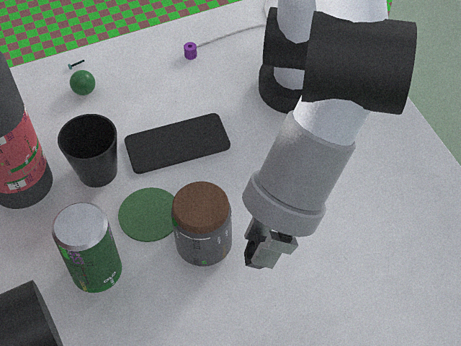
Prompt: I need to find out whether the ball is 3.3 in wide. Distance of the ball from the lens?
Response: 40.4 in

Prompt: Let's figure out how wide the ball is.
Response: 1.5 in

